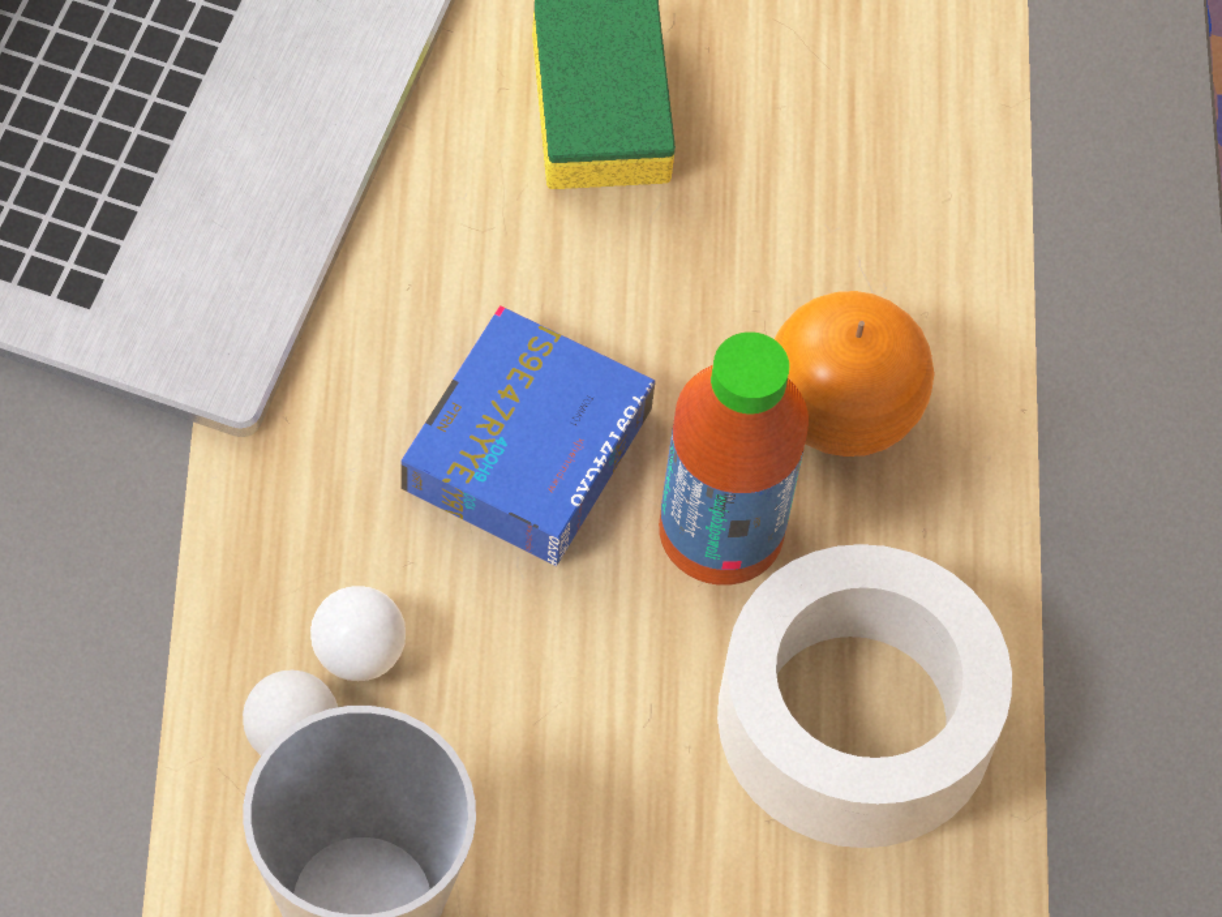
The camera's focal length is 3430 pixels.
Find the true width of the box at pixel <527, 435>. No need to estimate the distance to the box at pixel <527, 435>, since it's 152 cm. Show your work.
Depth ≈ 152.0 cm (as stated)
Endpoints: (449, 387), (607, 481)
Size in the image = √((607 - 449)² + (481 - 387)²) = 184 px
True size = depth · size in the image / focal length = 152.0 · 184 / 3430 = 8.2 cm
